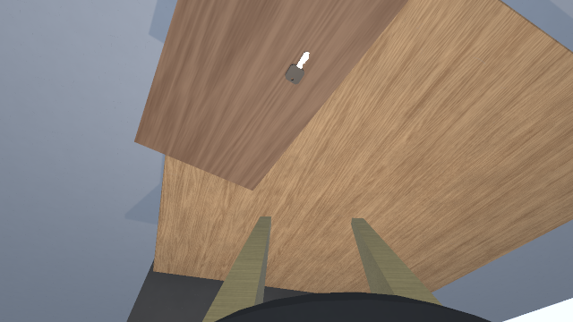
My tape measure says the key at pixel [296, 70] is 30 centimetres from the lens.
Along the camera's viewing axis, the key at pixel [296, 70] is 30 centimetres out.
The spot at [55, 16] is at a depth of 78 centimetres.
